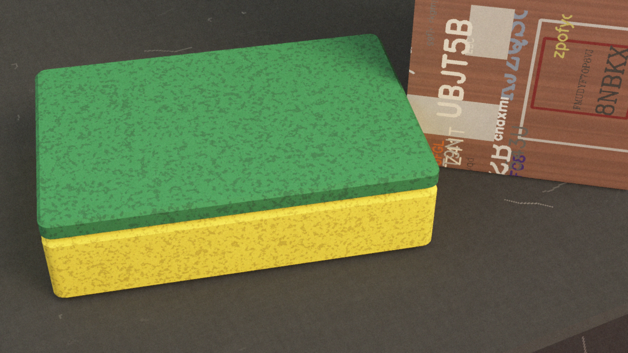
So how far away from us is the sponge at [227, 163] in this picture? The sponge at [227, 163] sits about 27.3 centimetres away.
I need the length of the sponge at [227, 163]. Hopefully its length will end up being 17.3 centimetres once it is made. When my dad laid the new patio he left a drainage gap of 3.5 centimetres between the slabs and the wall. close to 10.4 centimetres
